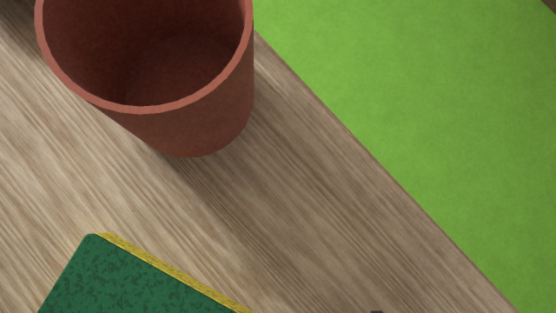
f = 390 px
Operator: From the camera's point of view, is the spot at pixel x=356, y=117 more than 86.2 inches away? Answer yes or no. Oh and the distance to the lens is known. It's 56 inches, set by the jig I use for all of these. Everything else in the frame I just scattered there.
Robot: No.
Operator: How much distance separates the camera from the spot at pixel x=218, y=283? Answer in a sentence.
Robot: That's 10.9 inches.
